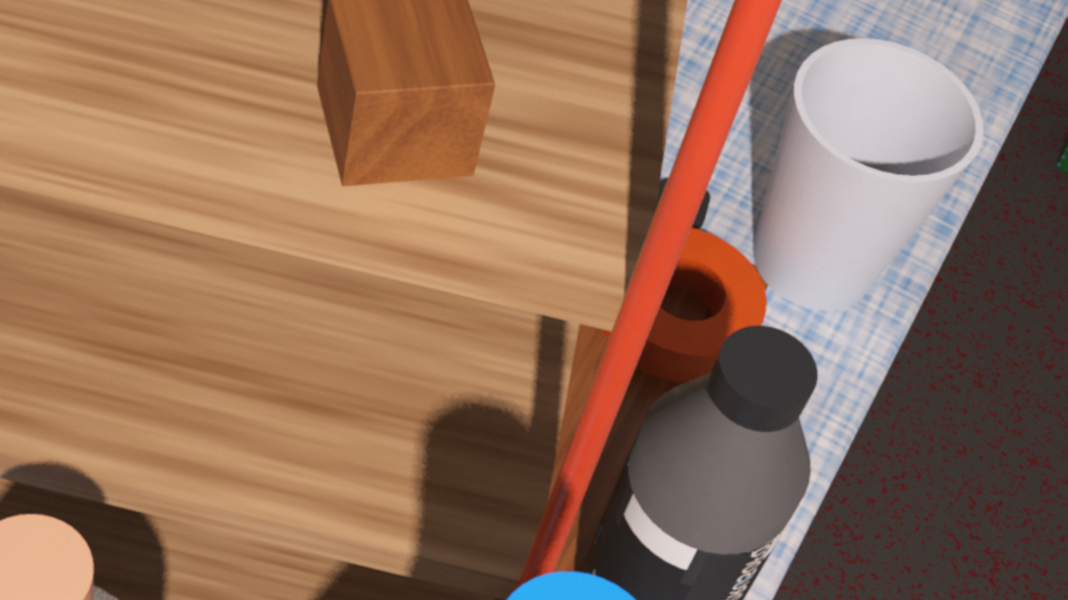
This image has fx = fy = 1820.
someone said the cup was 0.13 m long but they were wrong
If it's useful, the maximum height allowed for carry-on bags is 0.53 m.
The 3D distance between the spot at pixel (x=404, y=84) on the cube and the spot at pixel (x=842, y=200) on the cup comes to 0.35 m.
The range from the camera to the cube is 0.39 m.
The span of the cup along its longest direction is 0.11 m.
